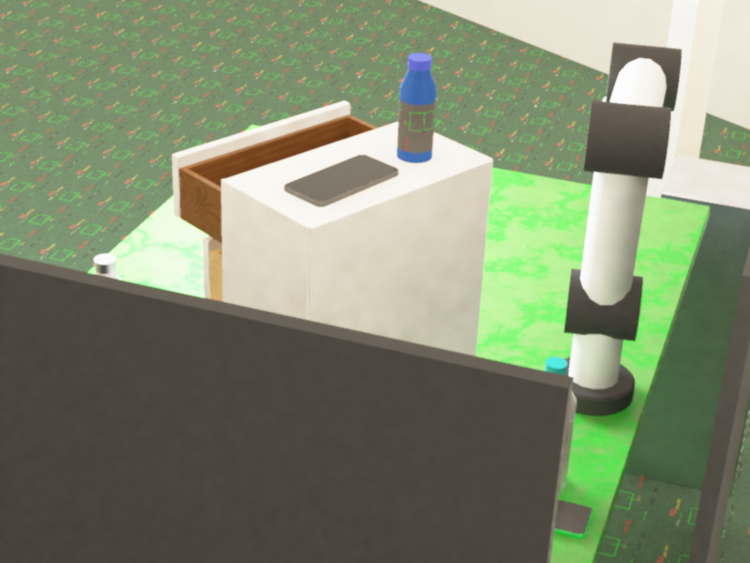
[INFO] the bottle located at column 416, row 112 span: 0.14 meters.
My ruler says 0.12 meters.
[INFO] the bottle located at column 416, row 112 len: 0.12 meters.
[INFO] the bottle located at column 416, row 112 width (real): 0.04 meters.
